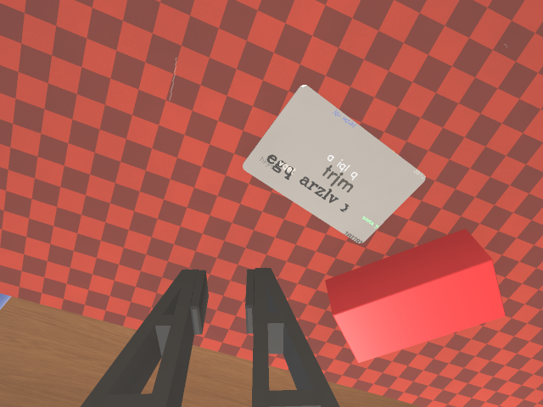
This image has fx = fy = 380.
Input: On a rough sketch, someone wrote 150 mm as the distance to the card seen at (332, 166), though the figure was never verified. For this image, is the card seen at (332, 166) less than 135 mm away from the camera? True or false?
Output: false
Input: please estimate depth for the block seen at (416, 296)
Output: approx. 208 mm
